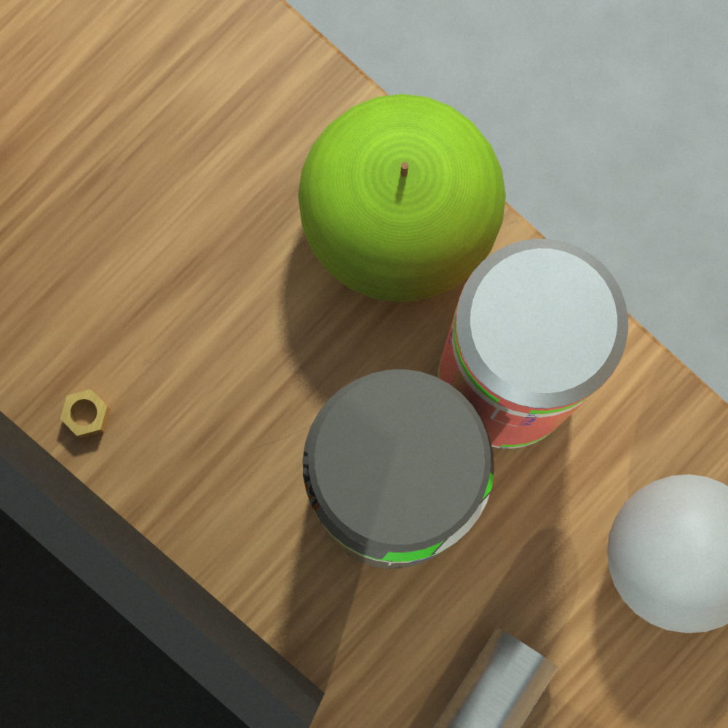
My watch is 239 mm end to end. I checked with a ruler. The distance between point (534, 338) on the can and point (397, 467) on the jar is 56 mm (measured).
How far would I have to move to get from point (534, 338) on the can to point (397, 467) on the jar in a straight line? 56 mm
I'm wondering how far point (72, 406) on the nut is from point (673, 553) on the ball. approx. 226 mm
